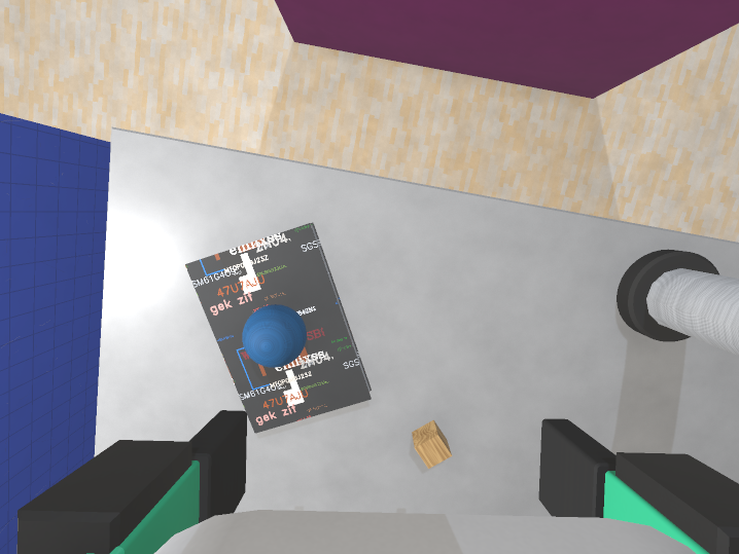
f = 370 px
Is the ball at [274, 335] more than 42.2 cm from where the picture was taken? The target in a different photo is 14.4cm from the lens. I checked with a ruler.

No.

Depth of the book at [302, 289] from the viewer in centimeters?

I'd say 35.7 cm.

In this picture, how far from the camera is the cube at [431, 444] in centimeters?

37.5 cm, roughly.

